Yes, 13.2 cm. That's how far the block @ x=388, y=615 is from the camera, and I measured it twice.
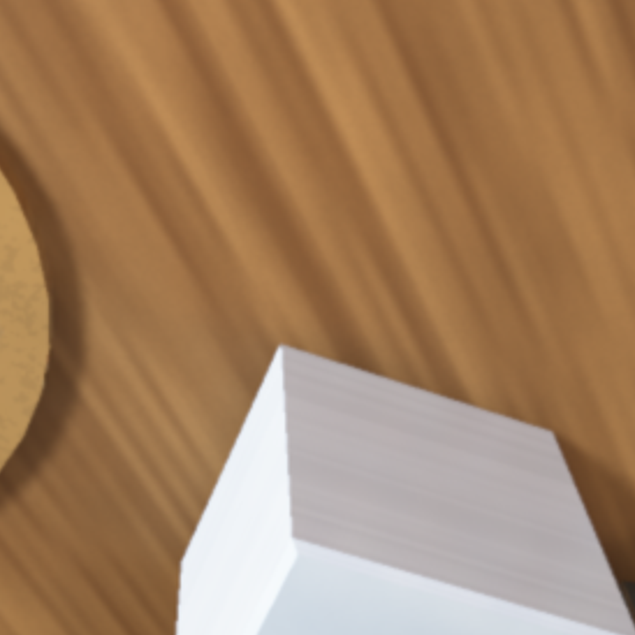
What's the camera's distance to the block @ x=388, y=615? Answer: 13.2 cm
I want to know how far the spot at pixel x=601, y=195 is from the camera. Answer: 15.7 cm
